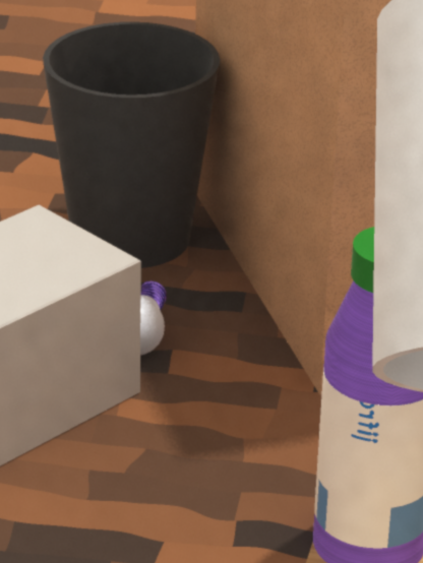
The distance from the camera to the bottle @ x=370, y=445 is 78 centimeters.
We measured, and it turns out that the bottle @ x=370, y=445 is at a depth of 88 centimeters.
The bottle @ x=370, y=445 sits 88 centimeters from the camera.
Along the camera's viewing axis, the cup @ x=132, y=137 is 109 centimeters out.
